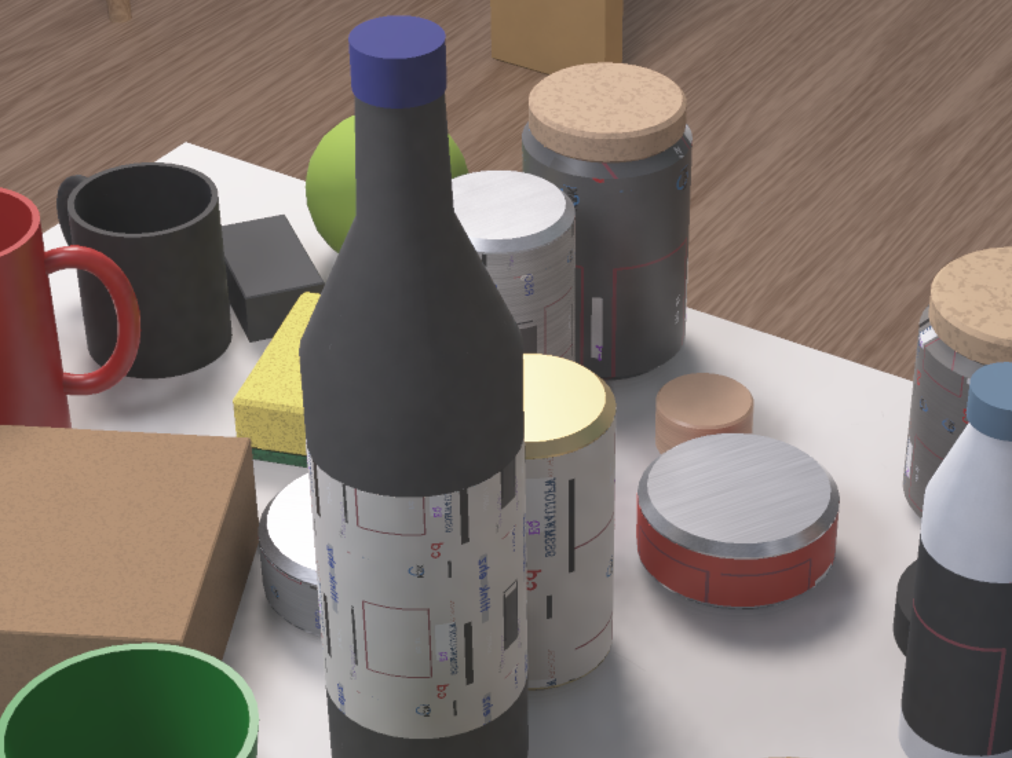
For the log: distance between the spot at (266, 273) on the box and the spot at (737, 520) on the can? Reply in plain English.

Just about 29.8 centimeters.

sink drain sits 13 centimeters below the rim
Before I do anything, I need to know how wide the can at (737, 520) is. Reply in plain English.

Close to 8.3 centimeters.

